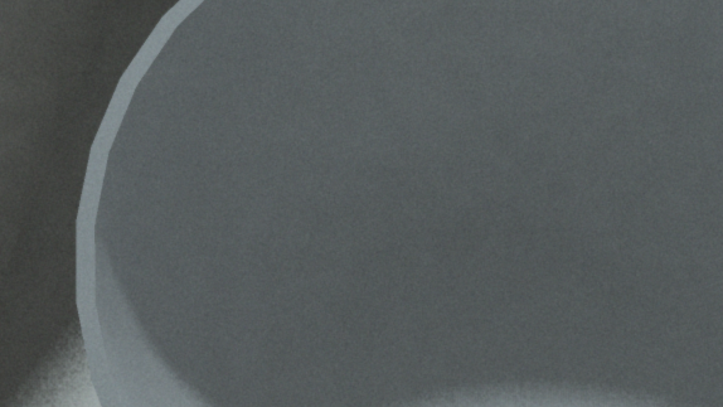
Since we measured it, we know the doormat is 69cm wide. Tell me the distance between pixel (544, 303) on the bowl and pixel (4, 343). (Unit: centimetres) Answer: 15.3
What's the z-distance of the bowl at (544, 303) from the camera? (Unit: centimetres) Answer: 53.1
